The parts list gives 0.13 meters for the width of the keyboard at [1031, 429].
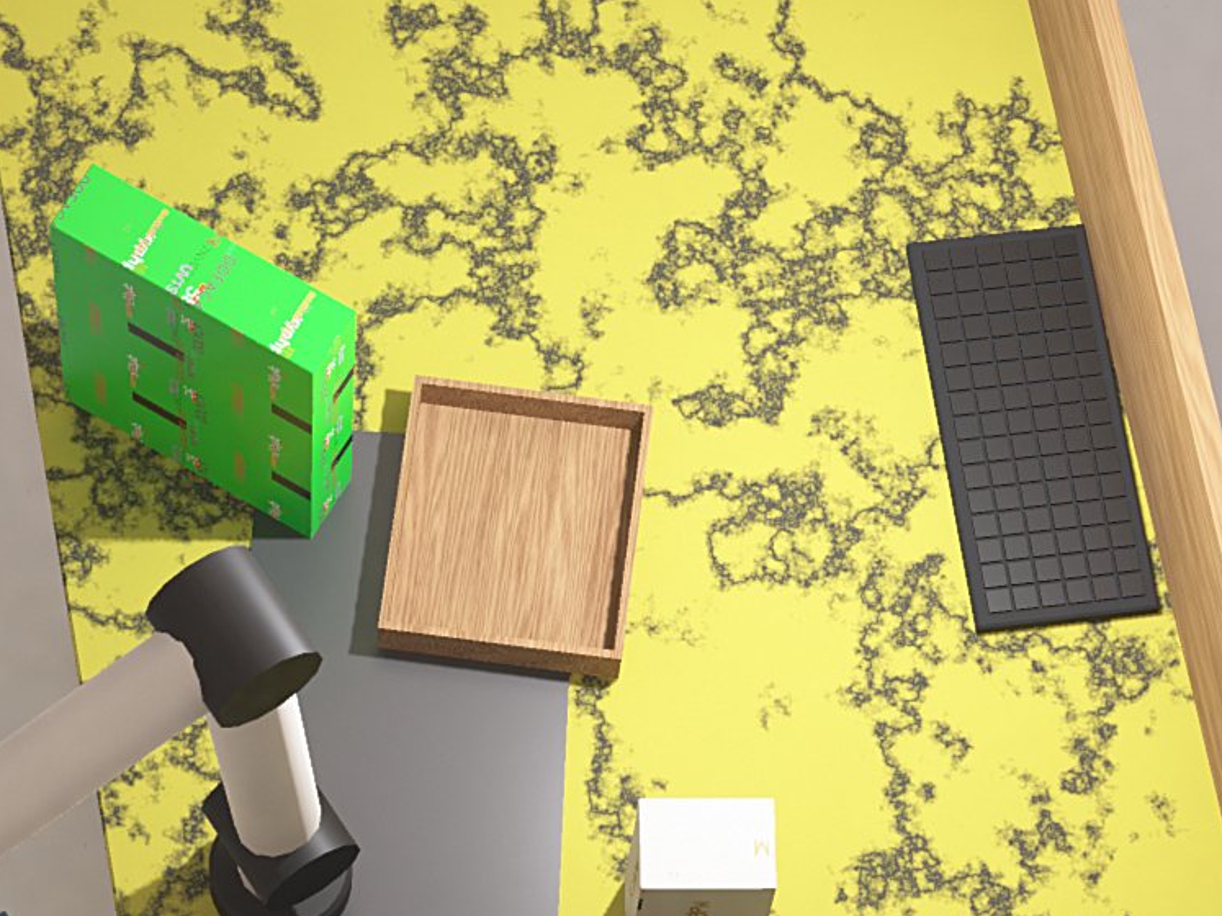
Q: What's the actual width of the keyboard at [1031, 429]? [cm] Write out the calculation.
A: Physical span = 13.0 cm, as given
Answer: 13.0 cm
